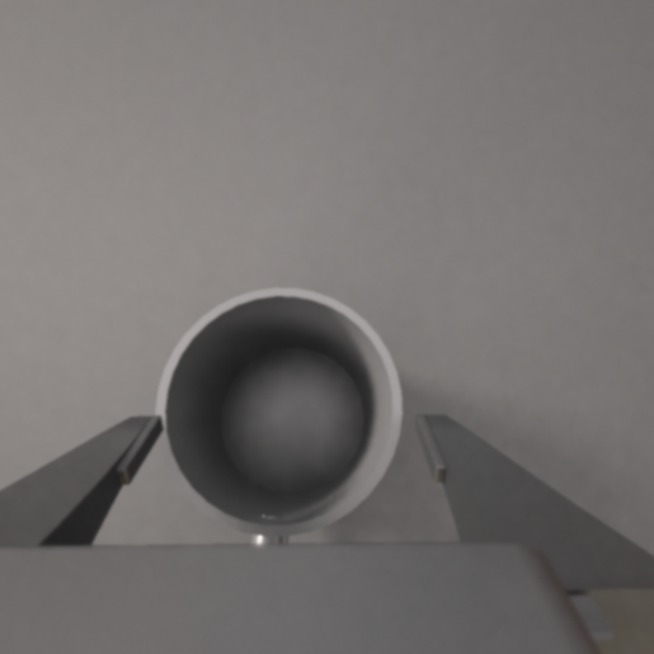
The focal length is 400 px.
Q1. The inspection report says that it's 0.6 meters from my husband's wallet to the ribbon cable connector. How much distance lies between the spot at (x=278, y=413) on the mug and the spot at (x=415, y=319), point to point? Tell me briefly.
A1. It's about 0.09 meters.

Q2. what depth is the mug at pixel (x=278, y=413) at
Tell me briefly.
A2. It's about 0.2 meters away.

